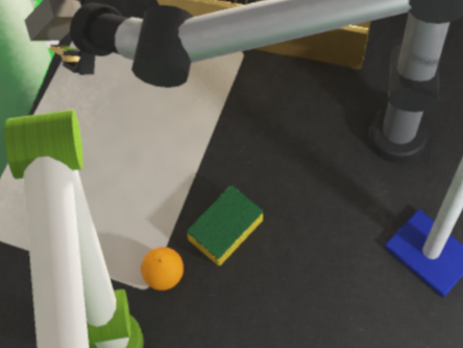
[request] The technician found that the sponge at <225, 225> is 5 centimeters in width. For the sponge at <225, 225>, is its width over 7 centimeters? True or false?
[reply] false
